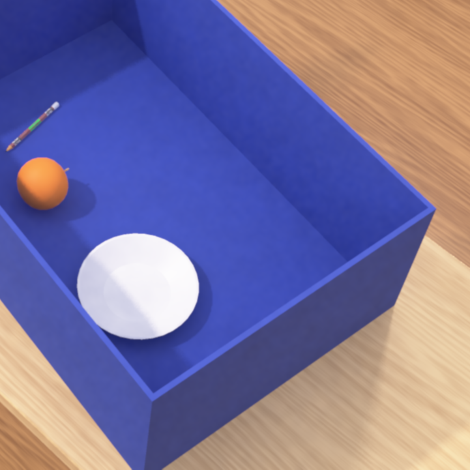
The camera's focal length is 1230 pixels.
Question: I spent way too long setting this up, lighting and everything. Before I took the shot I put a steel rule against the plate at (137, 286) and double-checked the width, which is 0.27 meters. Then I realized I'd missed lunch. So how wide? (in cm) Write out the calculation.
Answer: Real span = 27.0 cm (given)
There's nothing to calculate: the width is 27.0 cm.
